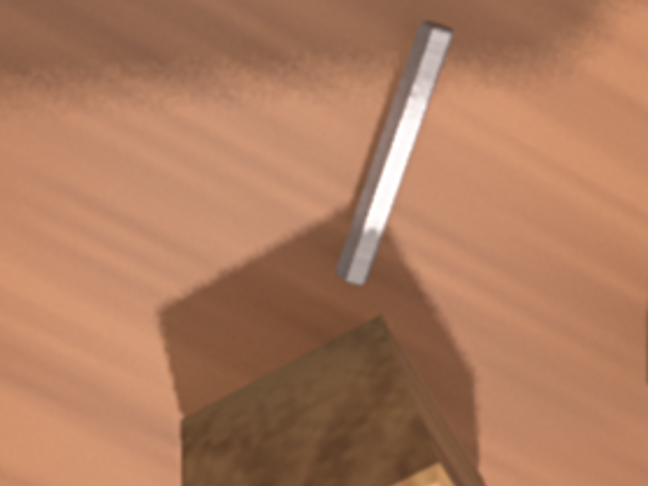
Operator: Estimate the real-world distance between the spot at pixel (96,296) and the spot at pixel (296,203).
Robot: About 1.1 inches.
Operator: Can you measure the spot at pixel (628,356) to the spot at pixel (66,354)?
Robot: About 3 inches.
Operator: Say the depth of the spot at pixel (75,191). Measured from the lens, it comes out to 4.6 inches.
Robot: 4.6 inches.
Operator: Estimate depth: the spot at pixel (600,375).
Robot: About 5.5 inches.
